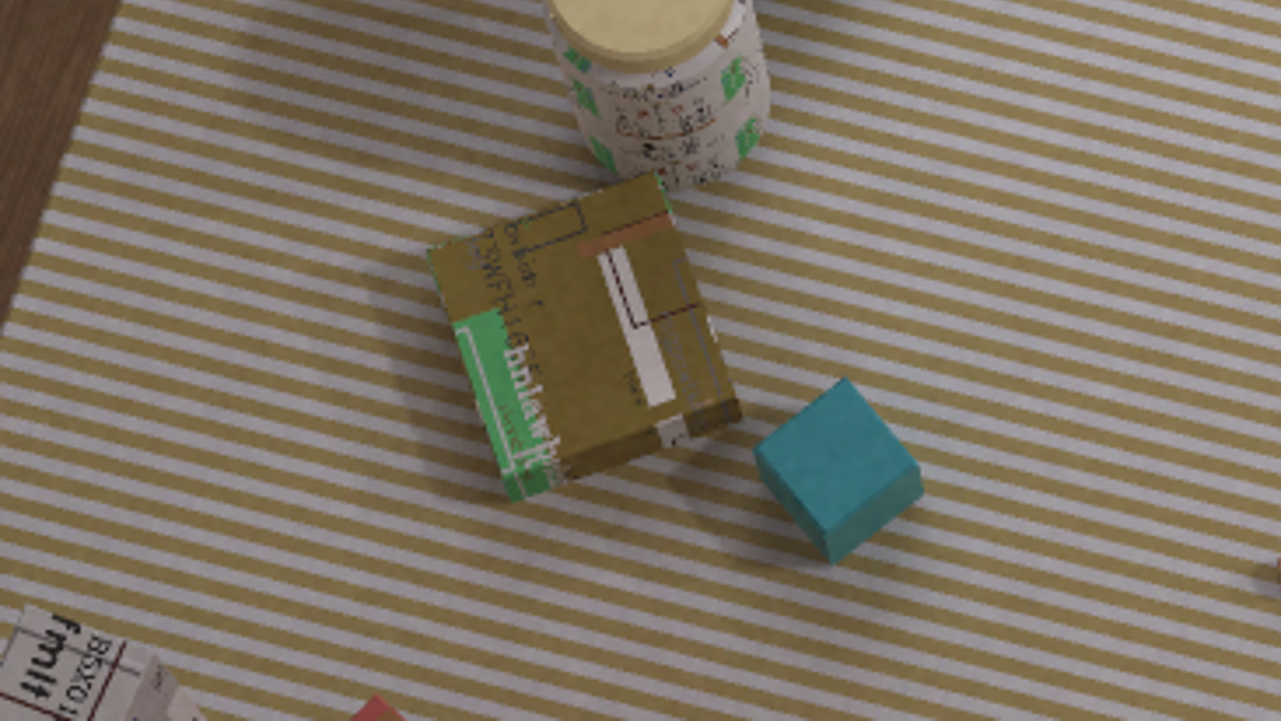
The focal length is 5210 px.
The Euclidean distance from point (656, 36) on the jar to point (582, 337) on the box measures 0.12 meters.
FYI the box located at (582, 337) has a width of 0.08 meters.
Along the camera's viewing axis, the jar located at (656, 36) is 1.65 meters out.
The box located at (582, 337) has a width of 0.08 meters.
